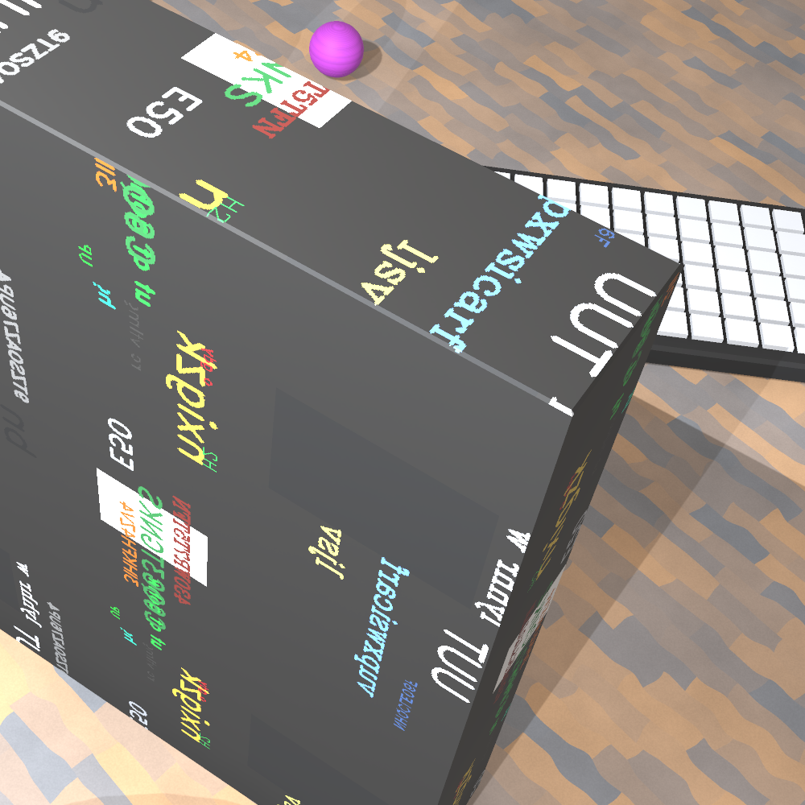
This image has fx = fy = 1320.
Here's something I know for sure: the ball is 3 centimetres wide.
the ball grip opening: 3 centimetres.
